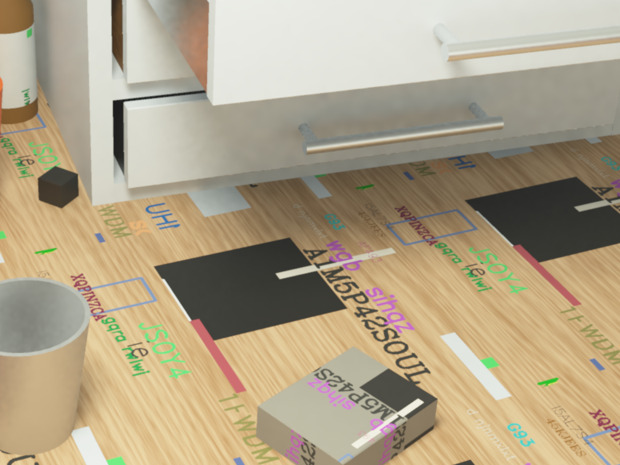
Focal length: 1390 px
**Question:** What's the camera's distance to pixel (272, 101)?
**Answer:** about 1.061 m

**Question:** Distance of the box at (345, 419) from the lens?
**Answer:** about 0.839 m

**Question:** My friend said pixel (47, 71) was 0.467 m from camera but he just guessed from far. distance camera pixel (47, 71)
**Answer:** about 1.179 m

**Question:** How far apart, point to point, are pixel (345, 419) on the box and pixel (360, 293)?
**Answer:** about 0.171 m

